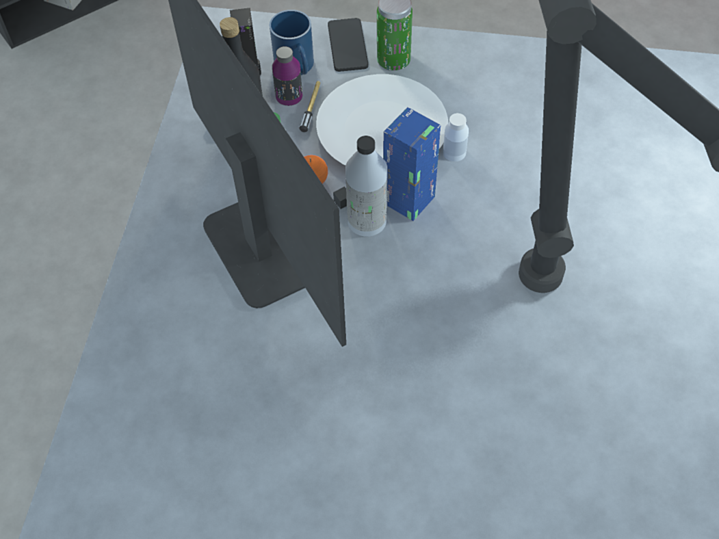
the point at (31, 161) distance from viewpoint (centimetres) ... 286
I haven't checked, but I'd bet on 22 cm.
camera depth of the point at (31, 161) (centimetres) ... 286
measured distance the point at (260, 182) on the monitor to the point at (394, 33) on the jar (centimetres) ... 51
